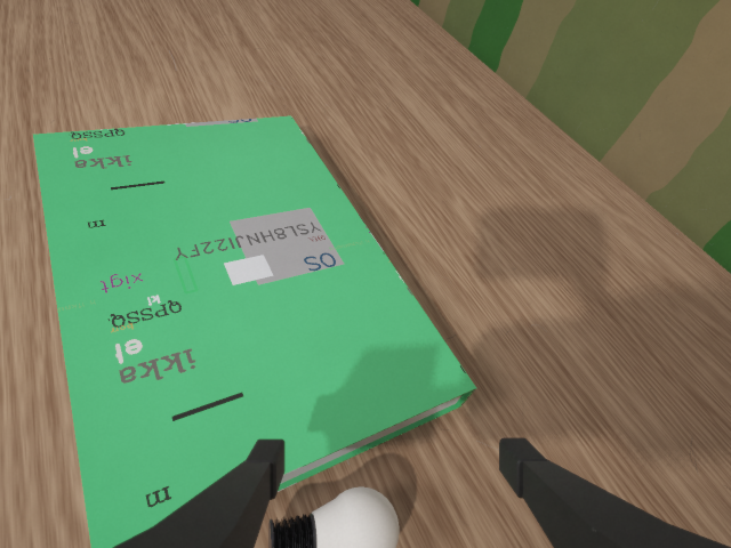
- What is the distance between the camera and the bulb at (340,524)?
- It's 14 cm away.
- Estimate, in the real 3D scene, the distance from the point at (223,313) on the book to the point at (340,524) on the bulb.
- About 9 cm apart.
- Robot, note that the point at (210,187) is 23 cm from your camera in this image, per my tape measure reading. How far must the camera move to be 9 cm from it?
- That comes to 14 cm.
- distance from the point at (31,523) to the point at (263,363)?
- Straight line: 8 cm.
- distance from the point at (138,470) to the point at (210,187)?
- It comes to 14 cm.
